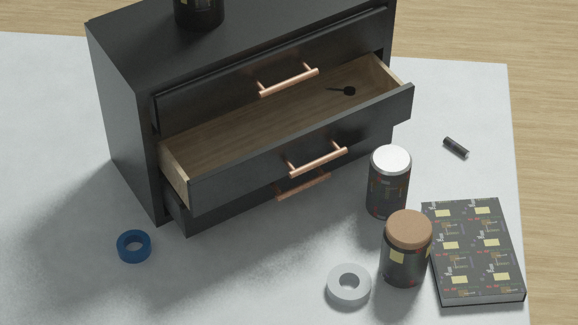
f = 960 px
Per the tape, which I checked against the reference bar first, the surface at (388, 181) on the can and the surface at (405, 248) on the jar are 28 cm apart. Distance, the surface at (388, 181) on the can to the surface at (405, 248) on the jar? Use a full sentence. The vector from the surface at (388, 181) on the can to the surface at (405, 248) on the jar has a length of 28 cm.
